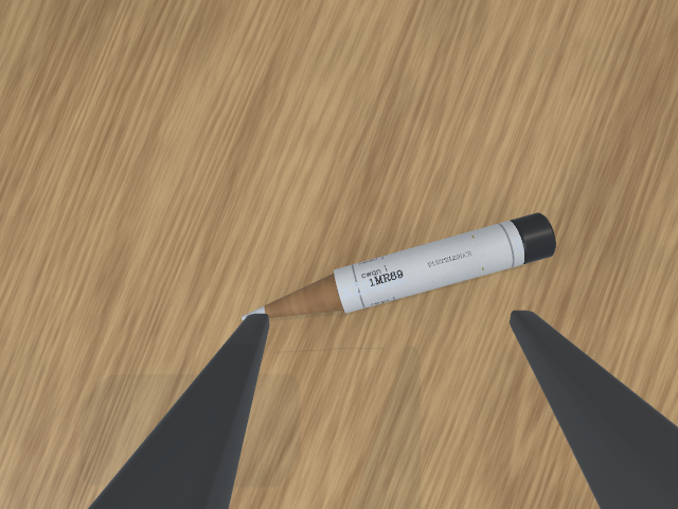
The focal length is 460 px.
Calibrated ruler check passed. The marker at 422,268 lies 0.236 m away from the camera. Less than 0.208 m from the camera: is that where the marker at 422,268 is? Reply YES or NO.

NO.

